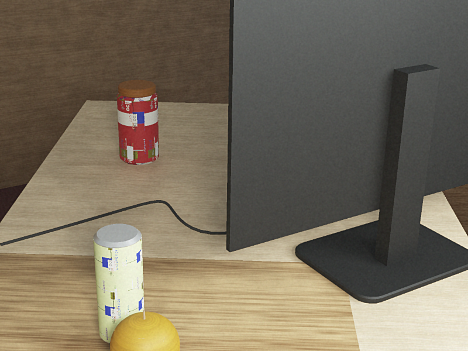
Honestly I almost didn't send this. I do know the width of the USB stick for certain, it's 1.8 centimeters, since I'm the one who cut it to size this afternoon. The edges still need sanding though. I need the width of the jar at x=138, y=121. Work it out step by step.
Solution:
Distance: about 133.7 cm
Opposite edges: (118, 123), (158, 122)
Apparent size = sqrt((158 - 118)^2 + (123 - 122)^2) = 40 px
Focal length: about 740 px
Physical size = distance * apparent size / focal length = 133.7 * 40 / 740 = 7.2 cm
